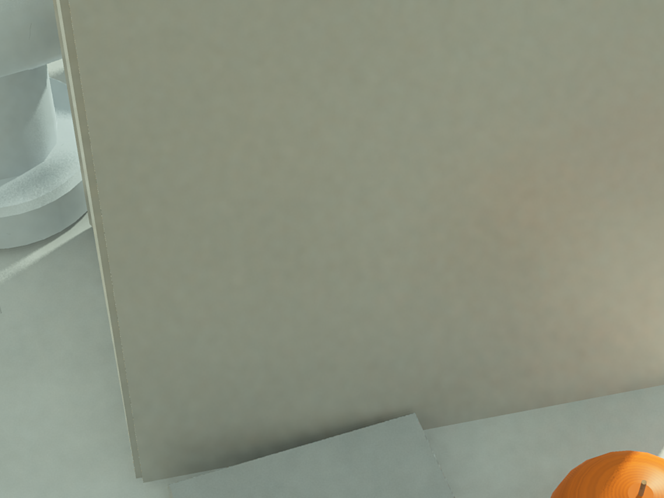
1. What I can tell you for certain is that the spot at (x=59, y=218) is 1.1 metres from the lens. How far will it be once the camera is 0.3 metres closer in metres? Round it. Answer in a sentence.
Going by the figure you gave, it's 0.8 metres.
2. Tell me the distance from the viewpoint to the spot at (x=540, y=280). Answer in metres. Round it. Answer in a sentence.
The camera is 0.92 metres from the spot at (x=540, y=280).
